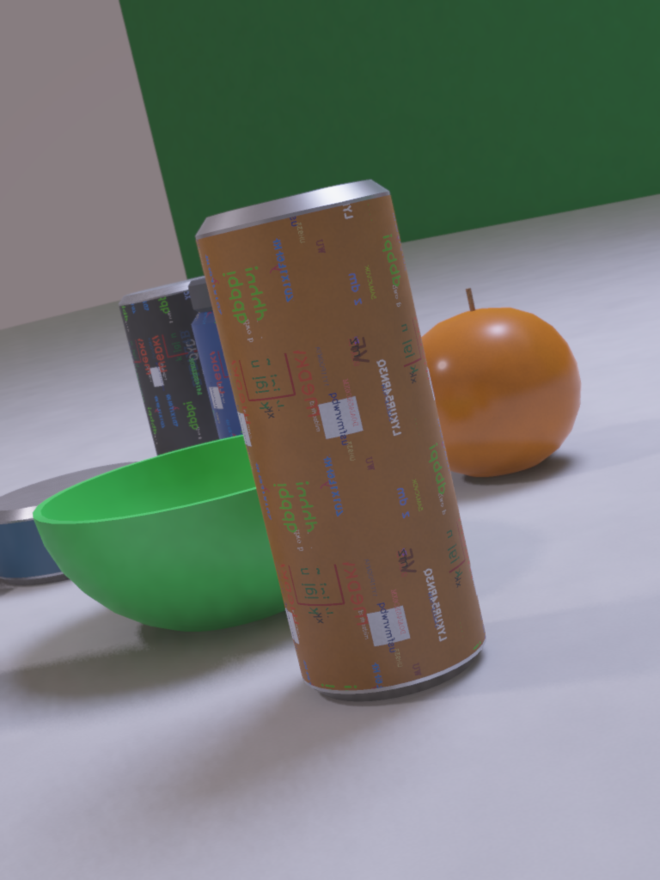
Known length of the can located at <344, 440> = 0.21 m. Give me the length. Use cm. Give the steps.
Physical span = 21.0 cm (from the question)
No estimate is needed, so the answer is 21.0 cm.
